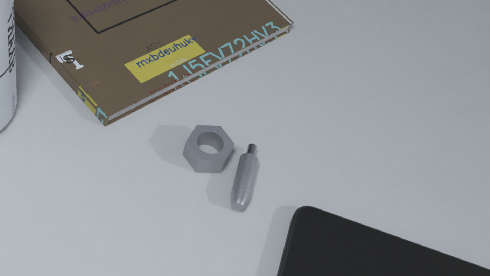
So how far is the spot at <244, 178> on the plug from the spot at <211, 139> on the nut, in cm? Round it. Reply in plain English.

About 4 cm.

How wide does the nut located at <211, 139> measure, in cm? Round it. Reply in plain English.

The nut located at <211, 139>: about 3 cm.

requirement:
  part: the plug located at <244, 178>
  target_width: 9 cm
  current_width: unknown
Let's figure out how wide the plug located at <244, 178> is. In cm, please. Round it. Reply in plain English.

1 cm, roughly.

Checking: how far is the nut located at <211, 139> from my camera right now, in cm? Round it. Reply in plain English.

I'd estimate 44 cm.

